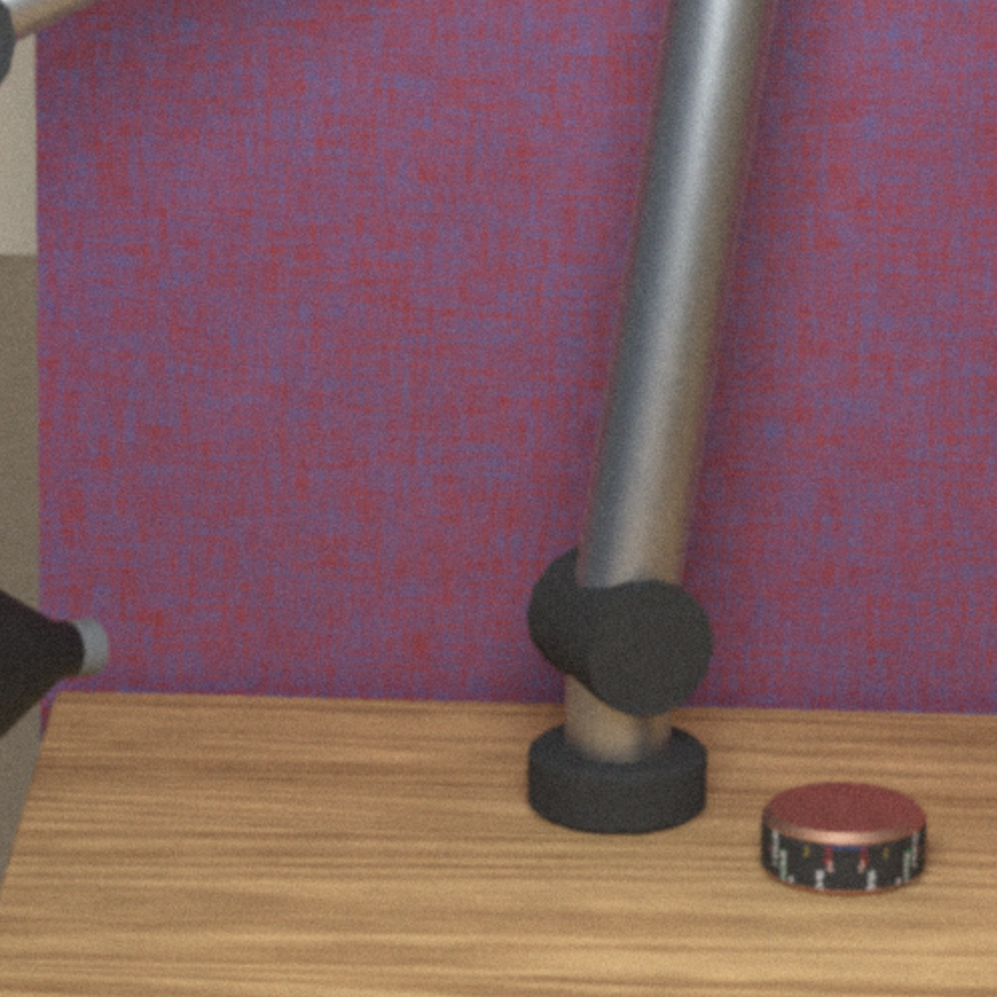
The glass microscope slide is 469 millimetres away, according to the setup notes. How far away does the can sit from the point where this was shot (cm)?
406 centimeters.
